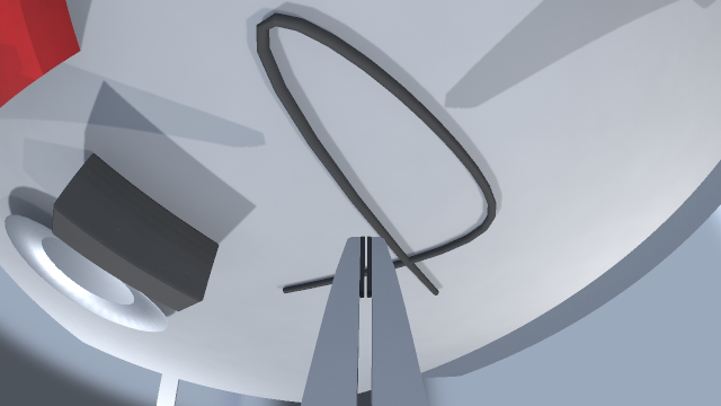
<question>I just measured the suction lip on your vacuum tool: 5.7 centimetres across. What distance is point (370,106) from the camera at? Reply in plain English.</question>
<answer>Around 12.8 centimetres.</answer>
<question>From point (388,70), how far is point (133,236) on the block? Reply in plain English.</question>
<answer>My estimate is 17.1 centimetres.</answer>
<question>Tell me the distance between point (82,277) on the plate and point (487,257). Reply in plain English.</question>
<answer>Around 47.5 centimetres, point to point.</answer>
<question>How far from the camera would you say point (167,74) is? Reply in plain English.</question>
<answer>Looks like 10.8 centimetres.</answer>
